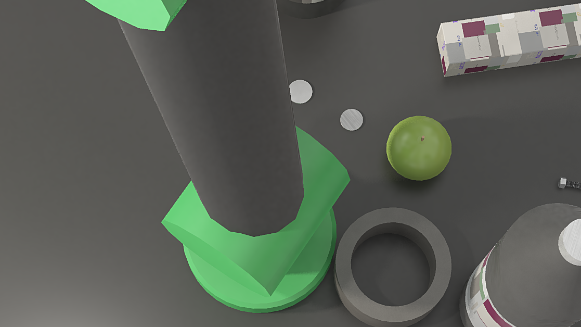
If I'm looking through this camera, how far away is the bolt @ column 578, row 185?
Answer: 1174 millimeters
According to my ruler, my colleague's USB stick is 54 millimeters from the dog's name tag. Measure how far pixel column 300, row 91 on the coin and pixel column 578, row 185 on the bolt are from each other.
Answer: 277 millimeters
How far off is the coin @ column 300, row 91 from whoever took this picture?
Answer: 1202 millimeters
